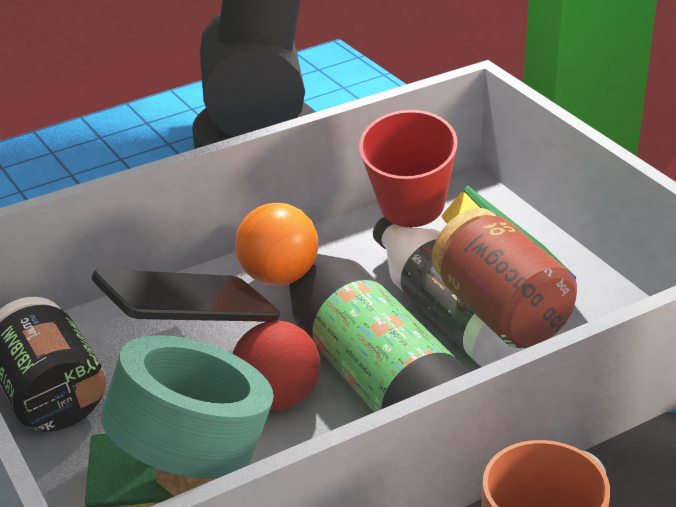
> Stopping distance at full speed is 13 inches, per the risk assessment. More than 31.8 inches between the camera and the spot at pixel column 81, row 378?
Yes.
